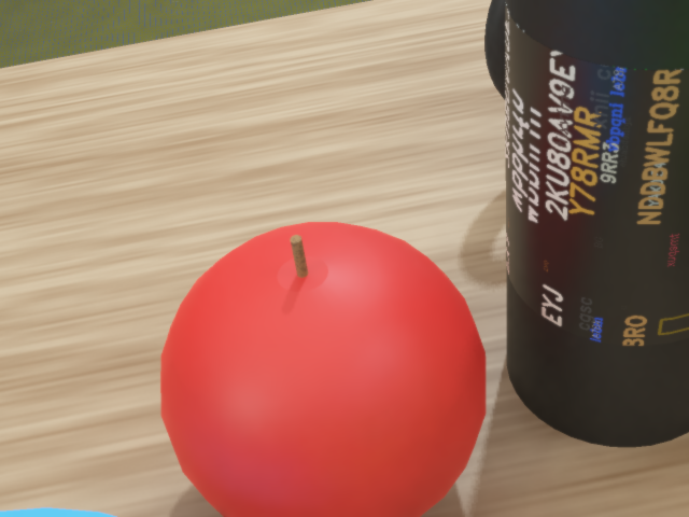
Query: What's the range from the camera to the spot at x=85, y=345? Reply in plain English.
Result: Its depth is about 306 mm.
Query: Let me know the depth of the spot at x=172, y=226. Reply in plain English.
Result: It's about 344 mm away.
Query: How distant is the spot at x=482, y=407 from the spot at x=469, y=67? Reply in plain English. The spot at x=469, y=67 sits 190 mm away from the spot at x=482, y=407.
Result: I get 190 mm.
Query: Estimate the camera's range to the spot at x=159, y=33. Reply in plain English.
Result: The camera is 2027 mm from the spot at x=159, y=33.
